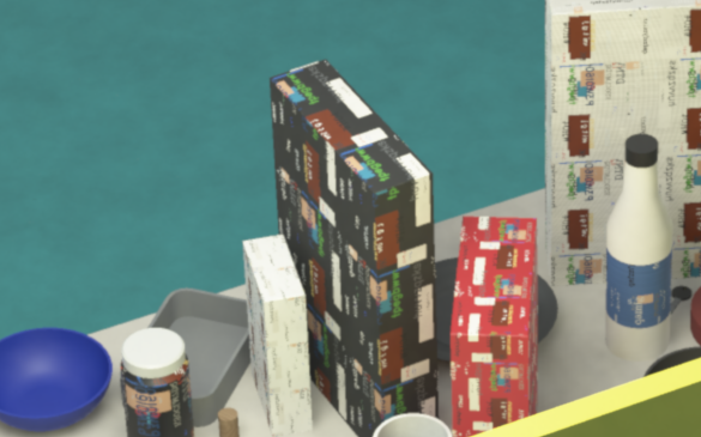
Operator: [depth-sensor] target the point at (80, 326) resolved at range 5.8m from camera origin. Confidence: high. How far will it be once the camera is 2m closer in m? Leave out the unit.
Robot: 3.8
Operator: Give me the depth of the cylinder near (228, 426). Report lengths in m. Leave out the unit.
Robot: 4.26
